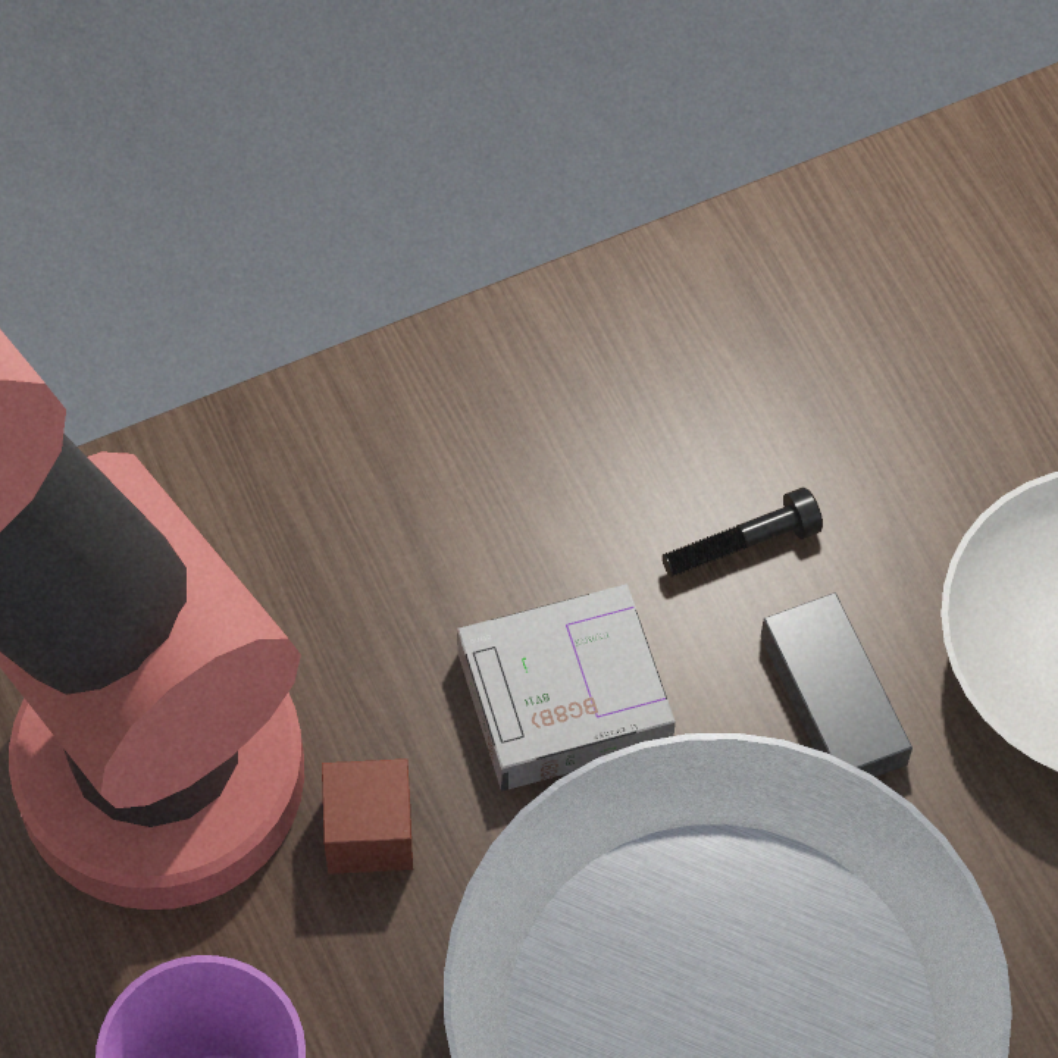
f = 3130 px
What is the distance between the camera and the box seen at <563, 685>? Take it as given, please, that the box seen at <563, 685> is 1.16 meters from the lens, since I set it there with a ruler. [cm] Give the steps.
Distance from the camera: about 116.0 cm (given)
Answer: 116.0 cm
